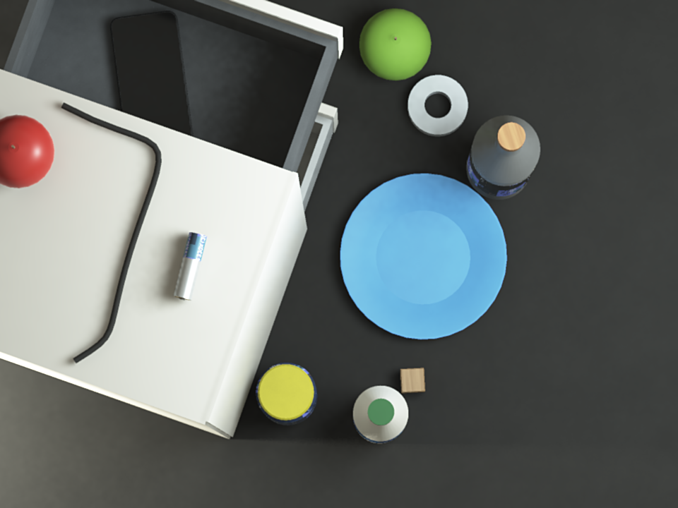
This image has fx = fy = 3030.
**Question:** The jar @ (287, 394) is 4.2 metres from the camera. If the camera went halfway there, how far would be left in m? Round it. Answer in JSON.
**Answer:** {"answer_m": 2.1}

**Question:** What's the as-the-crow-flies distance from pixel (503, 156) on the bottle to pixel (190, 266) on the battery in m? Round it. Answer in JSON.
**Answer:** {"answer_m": 0.6}

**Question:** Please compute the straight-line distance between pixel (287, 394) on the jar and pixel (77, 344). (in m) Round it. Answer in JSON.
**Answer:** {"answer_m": 0.6}

